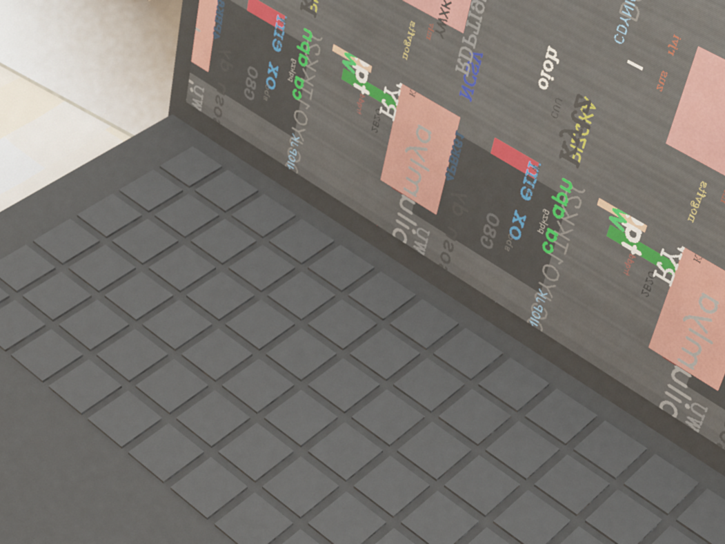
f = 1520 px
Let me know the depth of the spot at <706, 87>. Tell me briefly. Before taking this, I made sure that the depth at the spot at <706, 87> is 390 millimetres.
From what you told me, 390 millimetres.

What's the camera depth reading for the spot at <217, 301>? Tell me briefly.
The depth is 470 millimetres.

